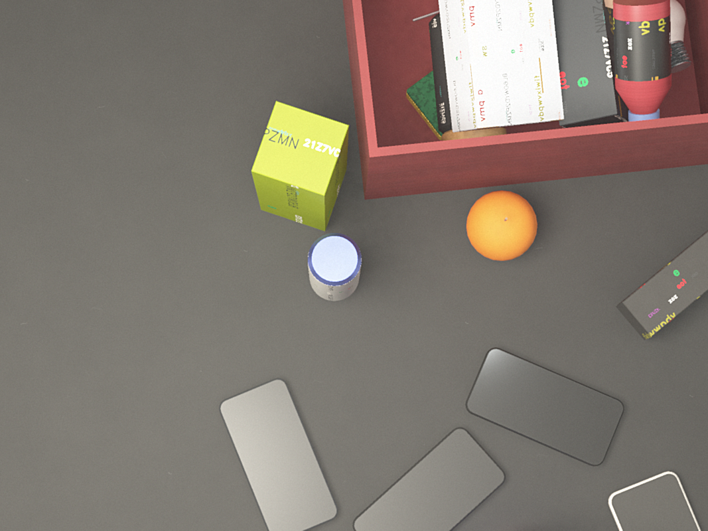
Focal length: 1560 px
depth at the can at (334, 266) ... 1.5 m.
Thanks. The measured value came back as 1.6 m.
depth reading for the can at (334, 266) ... 1.6 m.
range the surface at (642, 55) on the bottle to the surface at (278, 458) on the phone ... 0.6 m.
